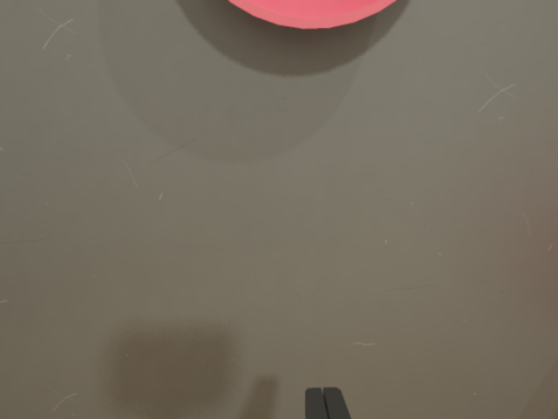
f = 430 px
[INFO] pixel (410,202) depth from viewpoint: 18.3 cm.
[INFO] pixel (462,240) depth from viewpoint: 18.8 cm.
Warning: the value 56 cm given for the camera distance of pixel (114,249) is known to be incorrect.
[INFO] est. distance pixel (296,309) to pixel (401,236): 5.8 cm.
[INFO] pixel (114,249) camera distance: 18.8 cm.
